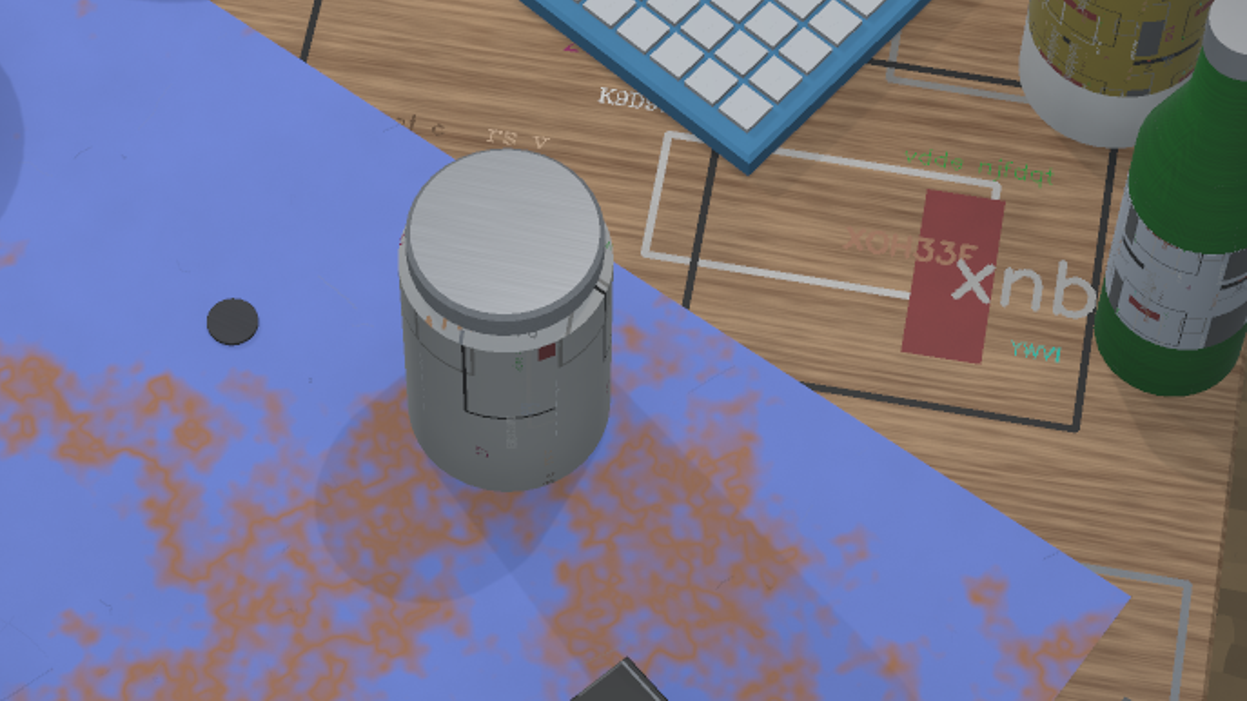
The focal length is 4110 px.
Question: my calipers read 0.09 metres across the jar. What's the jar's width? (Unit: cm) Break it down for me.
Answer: Real size ≈ 9.0 cm (from the question)
Answer: 9.0 cm
